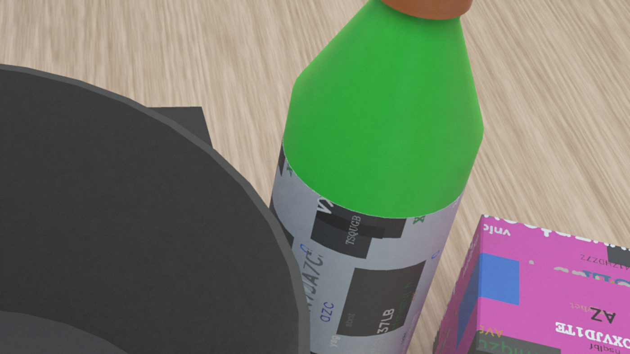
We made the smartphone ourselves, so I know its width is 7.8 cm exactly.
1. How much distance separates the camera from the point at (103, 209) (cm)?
The depth is 34.8 cm.
